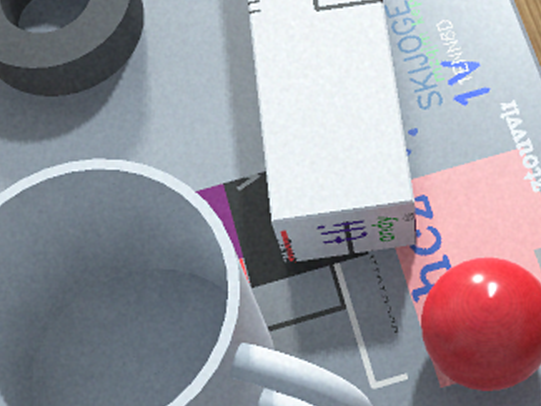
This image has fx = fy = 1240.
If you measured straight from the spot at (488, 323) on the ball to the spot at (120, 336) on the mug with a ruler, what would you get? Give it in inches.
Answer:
about 4.7 inches
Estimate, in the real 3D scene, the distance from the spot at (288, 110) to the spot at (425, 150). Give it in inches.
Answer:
about 2.1 inches
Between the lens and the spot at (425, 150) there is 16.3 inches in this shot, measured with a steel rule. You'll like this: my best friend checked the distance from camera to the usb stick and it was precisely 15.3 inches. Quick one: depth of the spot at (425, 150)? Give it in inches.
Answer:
16.3 inches
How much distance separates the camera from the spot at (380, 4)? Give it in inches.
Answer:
about 15.8 inches
